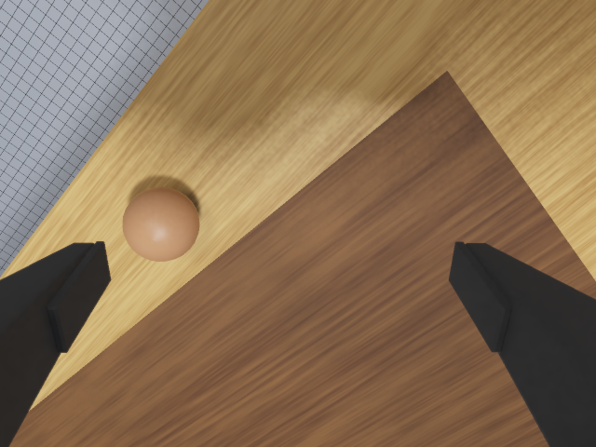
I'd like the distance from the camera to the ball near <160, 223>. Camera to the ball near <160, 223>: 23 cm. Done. The camera is 23 cm from the ball near <160, 223>.
